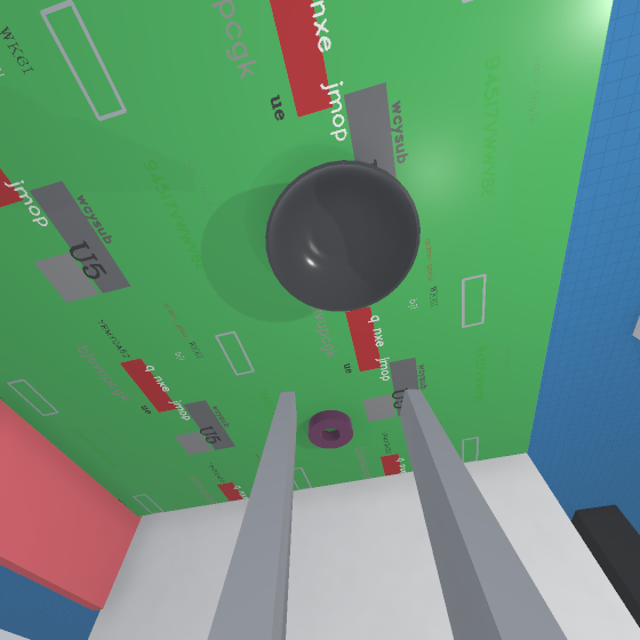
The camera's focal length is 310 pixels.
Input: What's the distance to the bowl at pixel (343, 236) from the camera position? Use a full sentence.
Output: Relative to the camera, the bowl at pixel (343, 236) sits at a depth of 33 cm.
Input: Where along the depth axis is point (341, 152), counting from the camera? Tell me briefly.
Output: In camera coordinates, point (341, 152) has a depth of 29 cm.
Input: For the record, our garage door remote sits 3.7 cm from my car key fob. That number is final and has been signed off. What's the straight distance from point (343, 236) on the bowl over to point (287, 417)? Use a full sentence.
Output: In the real scene, point (343, 236) on the bowl and point (287, 417) are separated by 27 cm, point to point.
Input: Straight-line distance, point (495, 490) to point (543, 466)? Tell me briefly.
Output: The distance from point (495, 490) to point (543, 466) is 191 cm.
